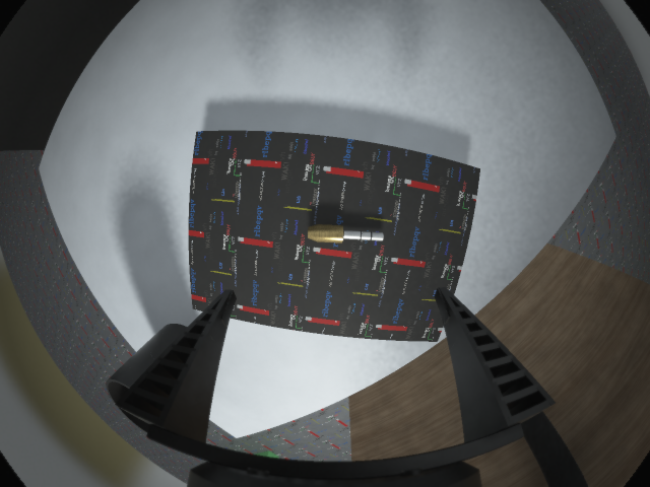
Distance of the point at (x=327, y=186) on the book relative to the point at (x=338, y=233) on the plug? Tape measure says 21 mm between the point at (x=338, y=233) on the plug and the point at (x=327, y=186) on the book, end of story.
21 mm
